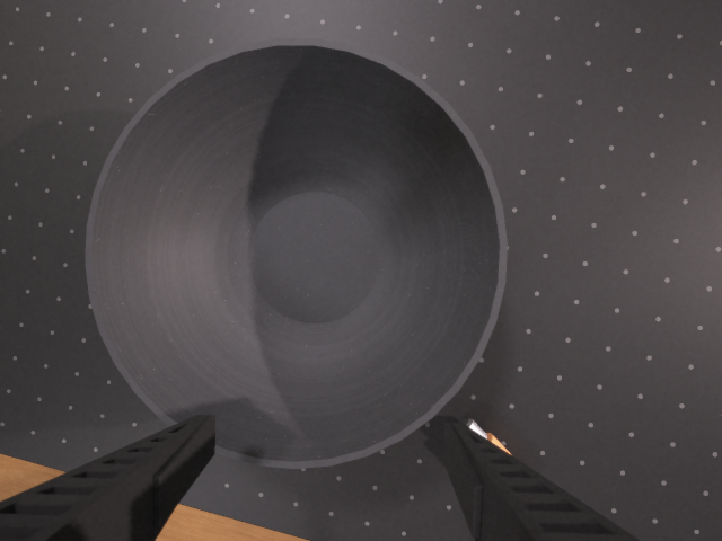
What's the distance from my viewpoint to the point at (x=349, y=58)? Approx. 15.3 centimetres
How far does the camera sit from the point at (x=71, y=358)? Approx. 22.5 centimetres
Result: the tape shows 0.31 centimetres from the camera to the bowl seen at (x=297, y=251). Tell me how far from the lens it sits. I think there's been a mix-up: it looks like 20.8 centimetres, not 0.31 centimetres.
